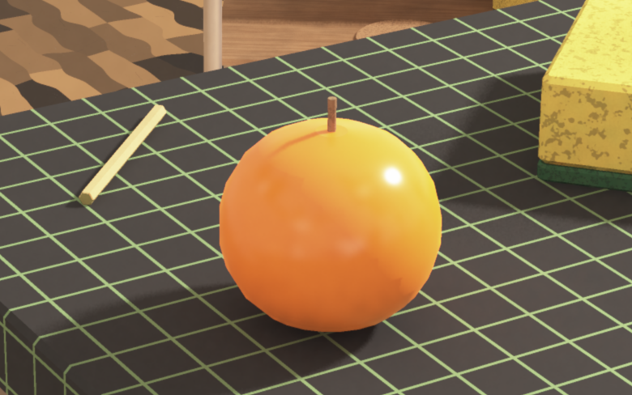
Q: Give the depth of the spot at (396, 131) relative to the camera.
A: 90.8 centimetres
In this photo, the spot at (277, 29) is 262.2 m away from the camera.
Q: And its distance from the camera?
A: 262.2 m can't be right. It looks like about 262.2 centimetres.
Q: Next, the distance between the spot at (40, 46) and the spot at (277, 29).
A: 81.6 centimetres
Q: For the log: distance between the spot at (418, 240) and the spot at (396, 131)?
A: 16.2 centimetres
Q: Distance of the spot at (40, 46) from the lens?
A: 337.5 centimetres
